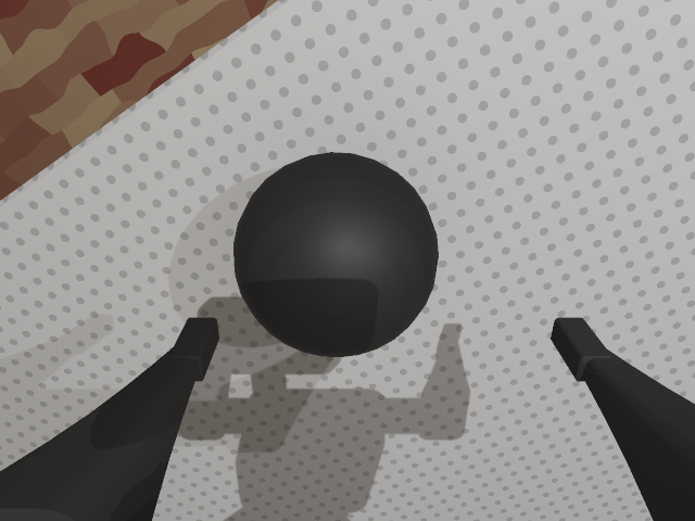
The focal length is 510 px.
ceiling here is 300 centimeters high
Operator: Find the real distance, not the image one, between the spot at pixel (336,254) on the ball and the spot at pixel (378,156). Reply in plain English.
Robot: Approximately 7 centimeters.
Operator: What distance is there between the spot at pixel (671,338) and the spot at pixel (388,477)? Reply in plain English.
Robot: Close to 15 centimeters.
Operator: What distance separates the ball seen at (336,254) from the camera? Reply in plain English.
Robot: 14 centimeters.
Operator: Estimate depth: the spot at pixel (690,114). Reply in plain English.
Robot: The spot at pixel (690,114) sits about 18 centimeters away.
